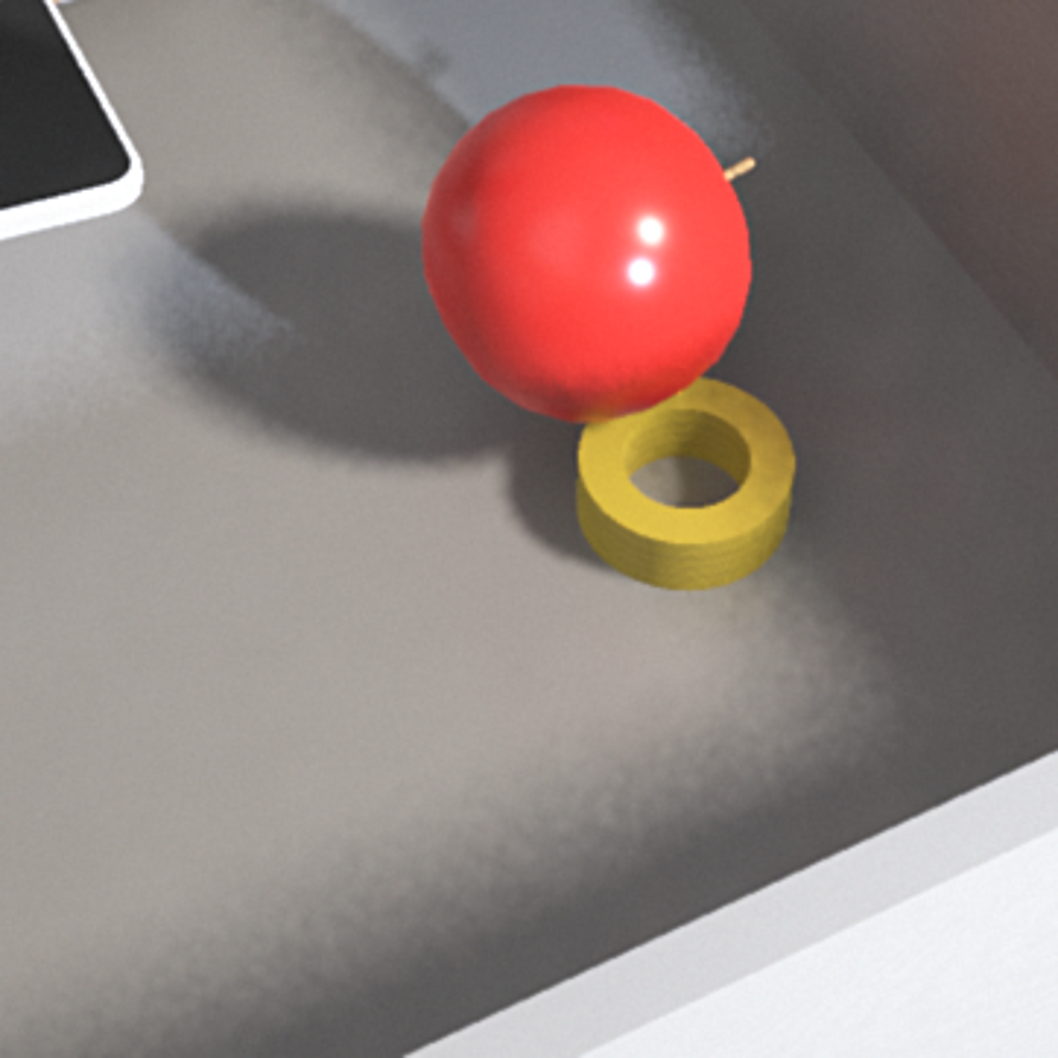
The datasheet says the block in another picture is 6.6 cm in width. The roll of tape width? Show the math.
Depth ≈ 88.1 cm
Endpoints: (580, 483), (790, 483)
Size in pixels = 790 − 580 = 210 px
Focal length ≈ 3580 px
True size = depth × size in pixels / focal length = 88.1 × 210 / 3580 = 5.2 cm
